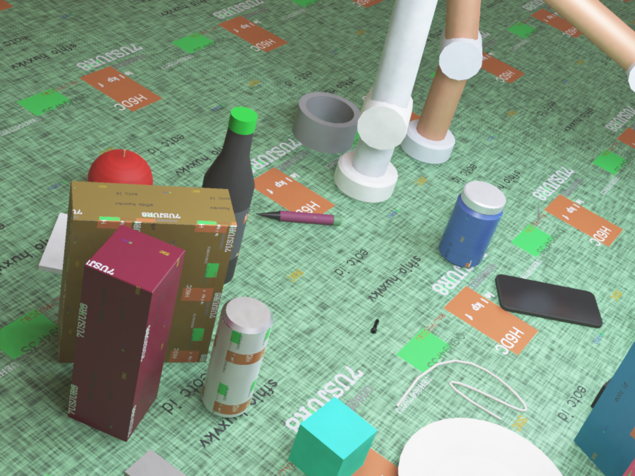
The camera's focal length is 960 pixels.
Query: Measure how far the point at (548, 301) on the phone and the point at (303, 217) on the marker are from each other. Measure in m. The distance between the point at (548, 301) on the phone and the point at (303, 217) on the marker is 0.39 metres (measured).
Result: 0.39 metres
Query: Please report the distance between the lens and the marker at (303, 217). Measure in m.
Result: approximately 1.469 metres
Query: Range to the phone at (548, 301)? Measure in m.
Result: approximately 1.457 metres
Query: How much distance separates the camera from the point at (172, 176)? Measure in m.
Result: approximately 1.495 metres
